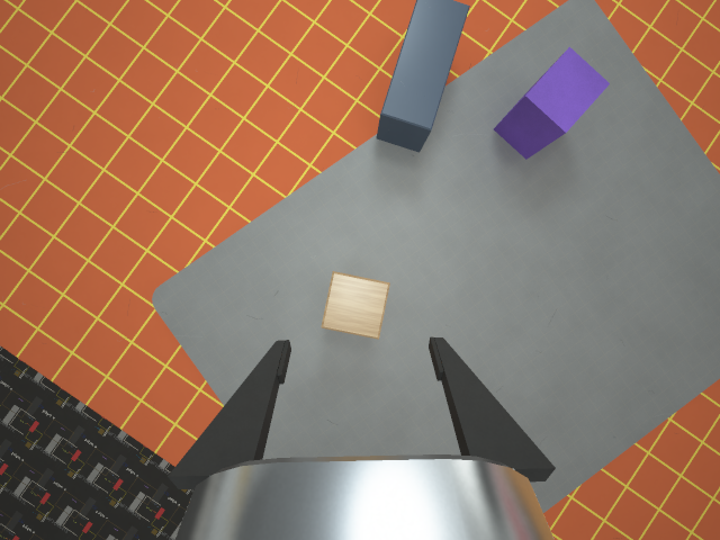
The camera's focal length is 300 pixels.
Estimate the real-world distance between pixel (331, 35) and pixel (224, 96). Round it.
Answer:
0.1 m
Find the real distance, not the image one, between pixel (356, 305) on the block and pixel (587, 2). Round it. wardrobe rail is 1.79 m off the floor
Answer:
0.32 m
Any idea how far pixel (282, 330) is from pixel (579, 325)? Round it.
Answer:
0.24 m
